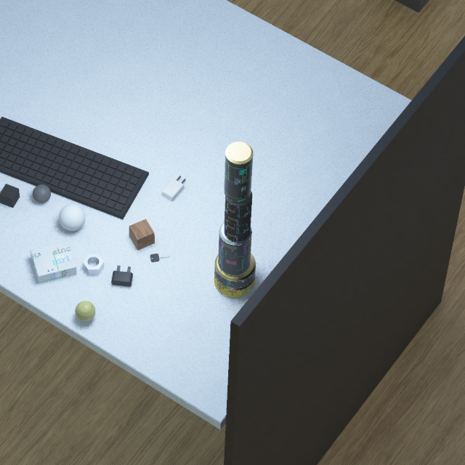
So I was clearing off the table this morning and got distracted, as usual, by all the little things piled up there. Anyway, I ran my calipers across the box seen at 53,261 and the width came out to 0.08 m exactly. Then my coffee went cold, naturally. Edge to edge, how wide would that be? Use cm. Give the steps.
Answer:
True size ≈ 8.0 cm (as stated)
Answer: 8.0 cm
